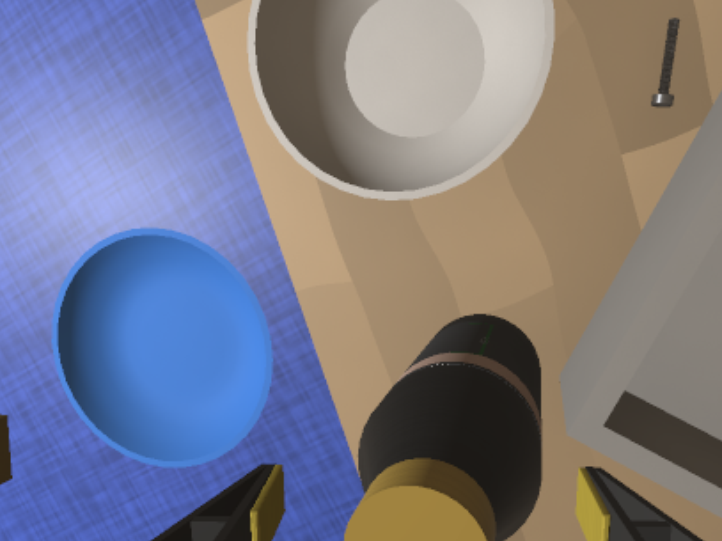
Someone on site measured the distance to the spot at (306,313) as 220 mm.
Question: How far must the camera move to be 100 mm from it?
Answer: 120 mm.

